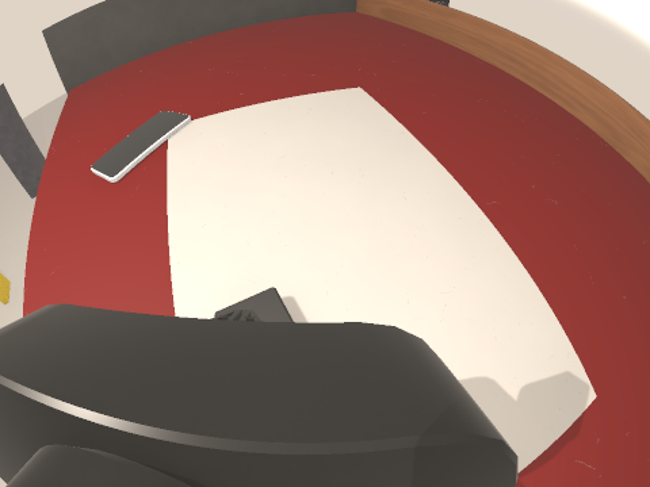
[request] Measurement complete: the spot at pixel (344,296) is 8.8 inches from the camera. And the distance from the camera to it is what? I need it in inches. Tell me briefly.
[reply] The depth is 8.8 inches.
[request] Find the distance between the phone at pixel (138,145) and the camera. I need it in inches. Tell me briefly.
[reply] The depth is 13 inches.
